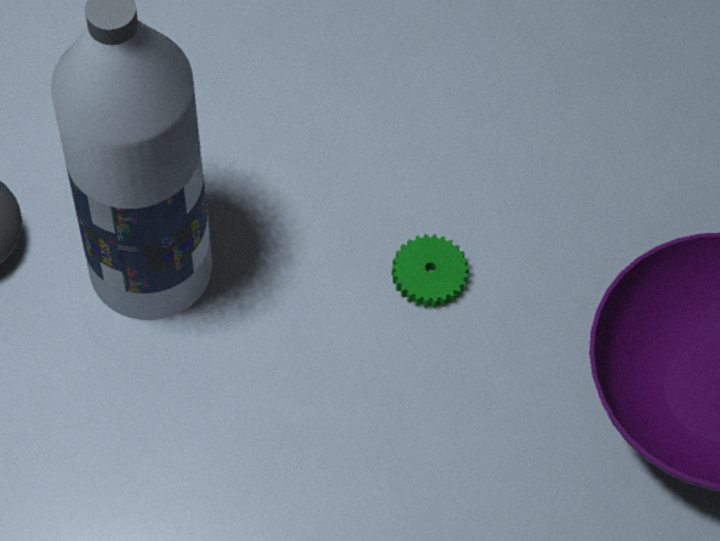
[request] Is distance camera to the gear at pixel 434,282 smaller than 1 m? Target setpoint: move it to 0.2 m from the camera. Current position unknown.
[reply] no
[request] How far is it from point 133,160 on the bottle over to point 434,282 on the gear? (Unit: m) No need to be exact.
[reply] 0.3 m
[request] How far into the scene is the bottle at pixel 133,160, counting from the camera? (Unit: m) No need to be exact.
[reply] 1.3 m
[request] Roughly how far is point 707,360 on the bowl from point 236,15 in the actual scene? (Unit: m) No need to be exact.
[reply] 0.4 m
